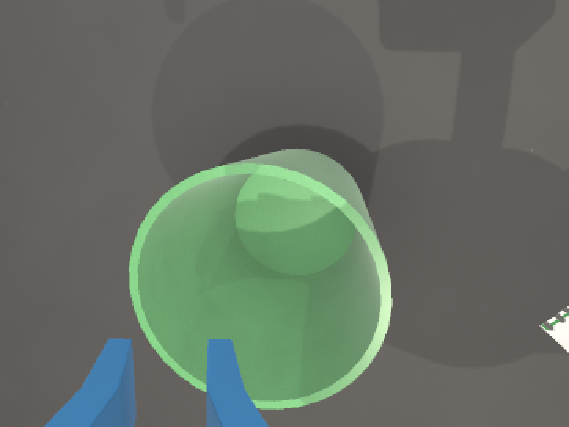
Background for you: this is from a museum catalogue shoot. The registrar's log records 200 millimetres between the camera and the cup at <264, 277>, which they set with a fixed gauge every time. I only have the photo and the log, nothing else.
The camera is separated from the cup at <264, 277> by 200 millimetres.
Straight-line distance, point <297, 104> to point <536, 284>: 89 millimetres.
